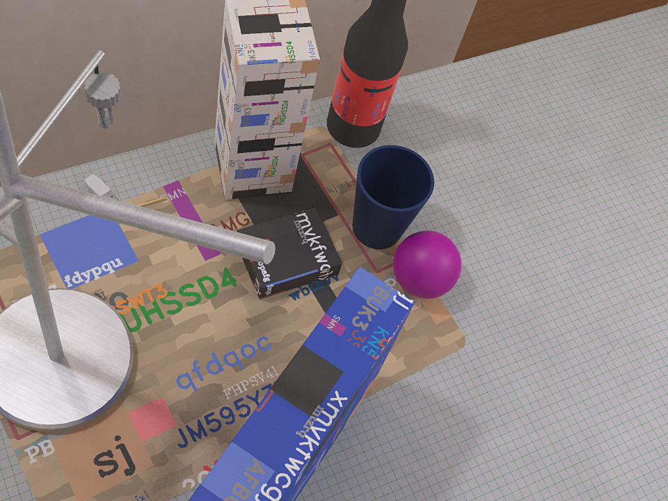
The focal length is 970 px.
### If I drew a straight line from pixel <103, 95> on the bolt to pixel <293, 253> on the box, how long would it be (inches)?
12.9 inches

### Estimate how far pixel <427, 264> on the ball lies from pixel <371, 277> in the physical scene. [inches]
6.7 inches

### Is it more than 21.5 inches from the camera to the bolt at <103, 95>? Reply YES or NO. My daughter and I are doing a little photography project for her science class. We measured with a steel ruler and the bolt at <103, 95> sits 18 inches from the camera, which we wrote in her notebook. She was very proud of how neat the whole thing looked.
NO

